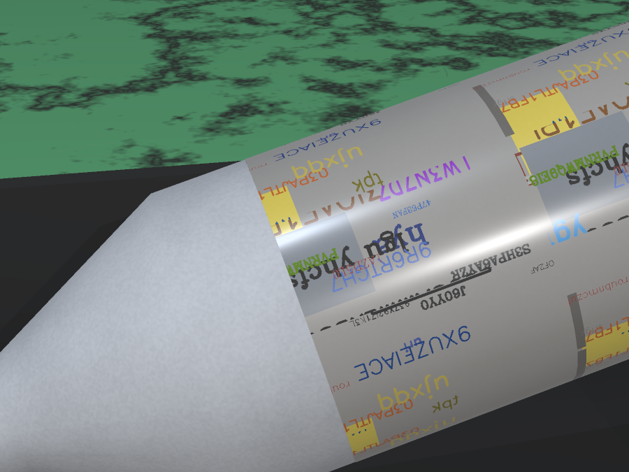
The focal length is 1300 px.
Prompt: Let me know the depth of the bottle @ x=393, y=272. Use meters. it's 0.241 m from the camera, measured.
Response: 0.241 m.

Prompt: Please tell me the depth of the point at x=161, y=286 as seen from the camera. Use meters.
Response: 0.244 m.

